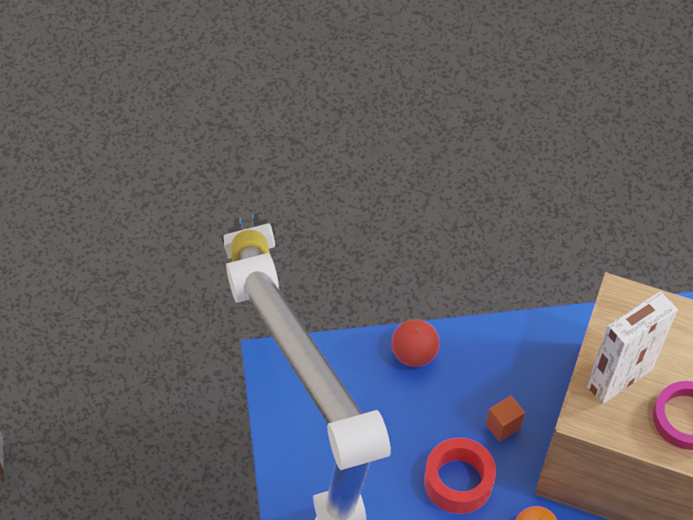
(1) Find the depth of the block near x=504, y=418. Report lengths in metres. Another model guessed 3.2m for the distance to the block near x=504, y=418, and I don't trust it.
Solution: 2.36
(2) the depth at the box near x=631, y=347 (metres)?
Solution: 2.06
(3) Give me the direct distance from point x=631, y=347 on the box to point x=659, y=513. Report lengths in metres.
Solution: 0.34
